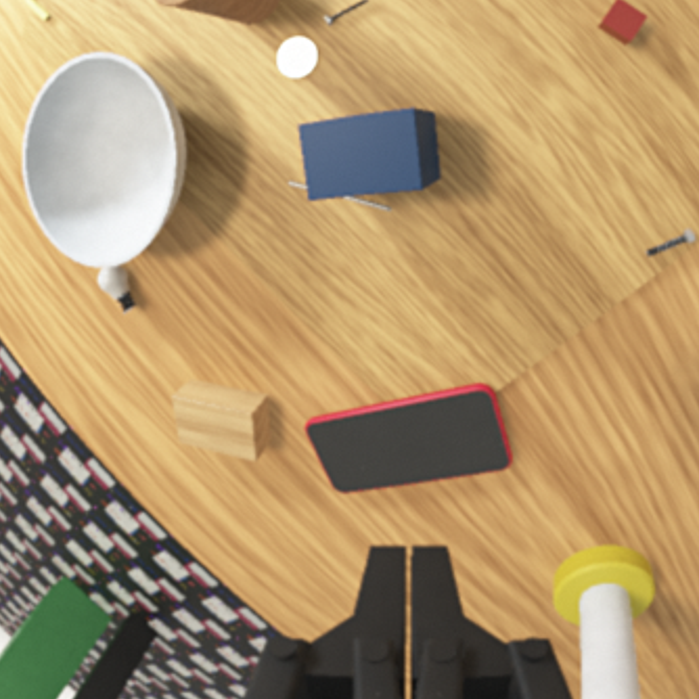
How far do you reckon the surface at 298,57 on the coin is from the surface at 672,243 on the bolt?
25 cm

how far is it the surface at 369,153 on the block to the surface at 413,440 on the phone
20.7 cm

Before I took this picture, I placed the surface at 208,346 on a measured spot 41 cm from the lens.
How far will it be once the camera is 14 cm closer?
27 cm

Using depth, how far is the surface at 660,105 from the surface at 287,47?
22.5 cm

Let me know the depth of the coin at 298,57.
29.4 cm

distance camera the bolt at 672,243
26.6 cm

